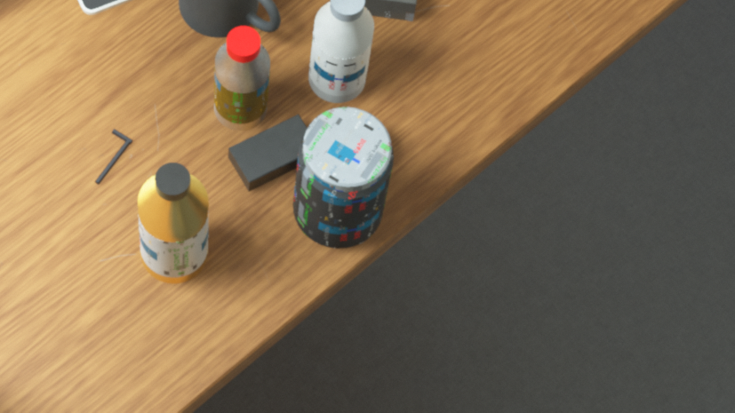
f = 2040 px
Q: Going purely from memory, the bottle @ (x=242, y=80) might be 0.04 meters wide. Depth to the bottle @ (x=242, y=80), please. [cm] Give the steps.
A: True size ≈ 4.8 cm
Edges: (214, 78), (268, 78)
Size in pixels = 268 - 214 = 54 px
Distance from the camera = focal length × true size / size in pixels = 2040 × 4.8 / 54 = 181.3 cm
